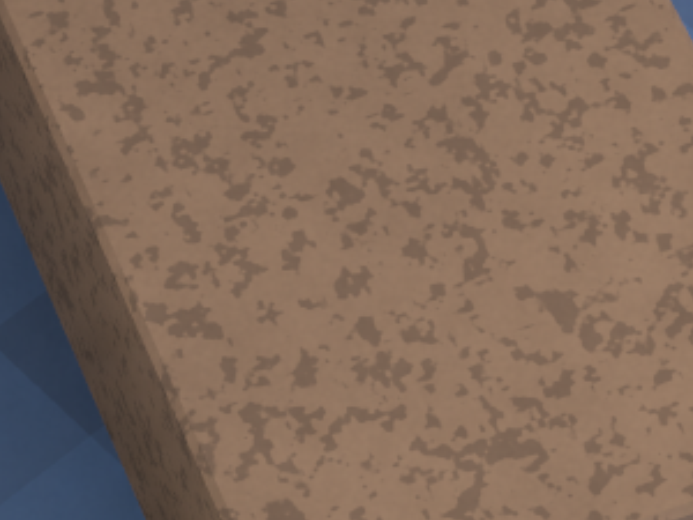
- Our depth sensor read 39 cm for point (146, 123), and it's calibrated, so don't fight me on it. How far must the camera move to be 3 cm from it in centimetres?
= 36
